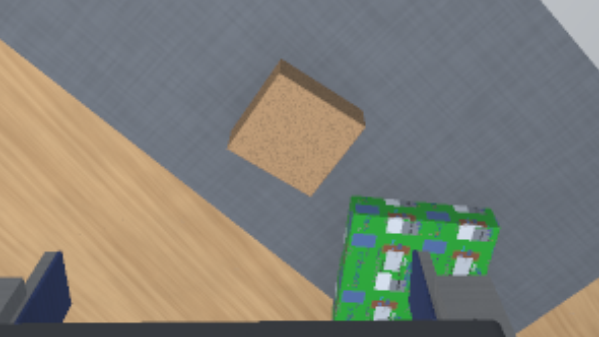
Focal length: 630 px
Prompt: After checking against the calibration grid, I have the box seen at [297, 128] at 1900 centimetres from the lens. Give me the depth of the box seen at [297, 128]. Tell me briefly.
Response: 1900 centimetres can't be right. It looks like about 47.9 centimetres.

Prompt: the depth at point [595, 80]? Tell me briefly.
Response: Somewhere near 49.1 centimetres.

